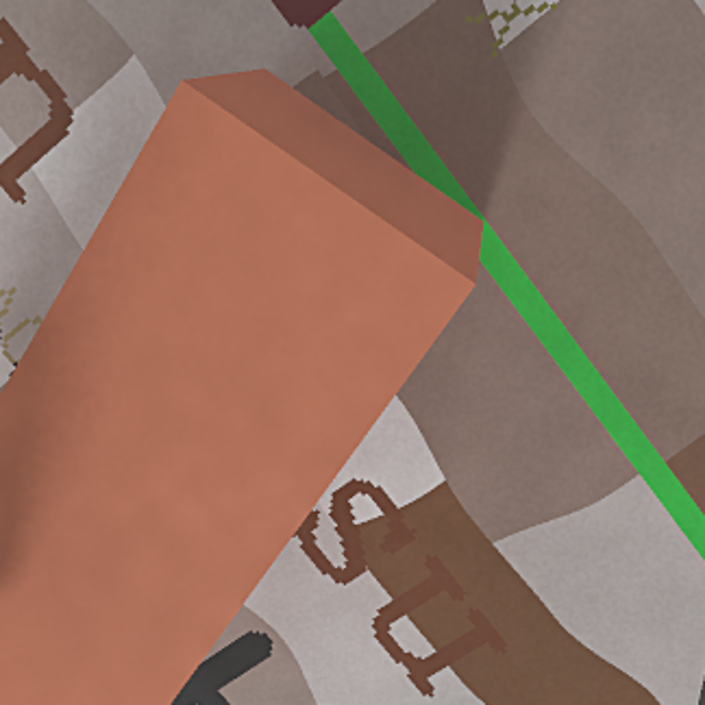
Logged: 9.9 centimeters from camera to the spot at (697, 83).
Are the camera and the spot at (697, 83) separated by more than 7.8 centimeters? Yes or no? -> yes
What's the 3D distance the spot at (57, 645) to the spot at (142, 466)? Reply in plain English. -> 1.8 centimeters
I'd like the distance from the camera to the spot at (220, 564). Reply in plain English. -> The depth is 8.7 centimeters.
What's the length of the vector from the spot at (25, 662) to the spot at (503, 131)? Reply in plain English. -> I get 6.2 centimeters.
